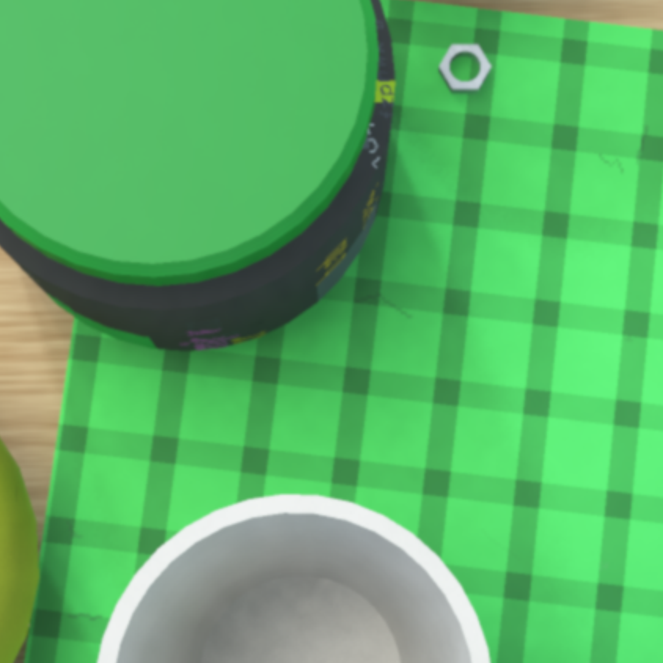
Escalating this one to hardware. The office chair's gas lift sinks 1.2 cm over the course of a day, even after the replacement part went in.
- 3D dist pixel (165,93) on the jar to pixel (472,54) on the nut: 11.3 cm
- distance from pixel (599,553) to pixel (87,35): 16.2 cm
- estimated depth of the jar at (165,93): 38.3 cm
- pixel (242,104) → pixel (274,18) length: 1.6 cm
